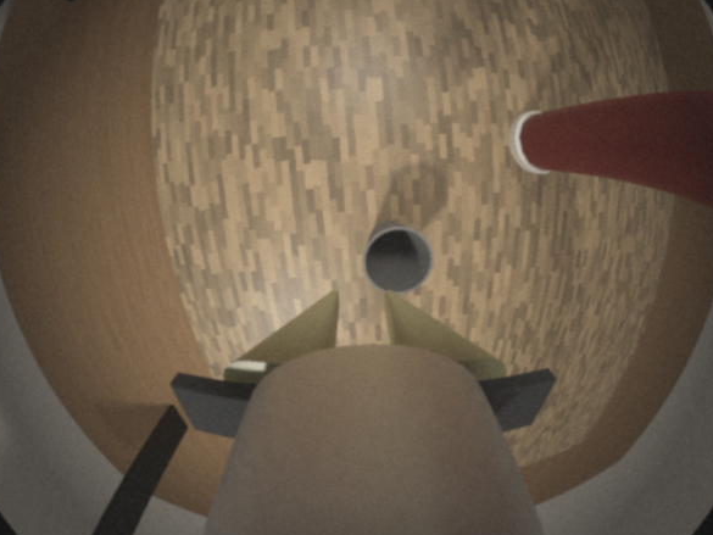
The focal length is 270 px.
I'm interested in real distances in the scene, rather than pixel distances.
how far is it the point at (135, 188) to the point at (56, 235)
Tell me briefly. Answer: About 40 inches, straight-line.
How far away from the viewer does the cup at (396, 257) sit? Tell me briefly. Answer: Depth: 13.7 inches.
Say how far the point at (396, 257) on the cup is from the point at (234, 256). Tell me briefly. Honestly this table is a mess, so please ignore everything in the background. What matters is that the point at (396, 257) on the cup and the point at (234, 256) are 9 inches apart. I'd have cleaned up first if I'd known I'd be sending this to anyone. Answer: 9 inches, as you mentioned.
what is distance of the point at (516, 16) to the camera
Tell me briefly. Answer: 9 inches from the camera.
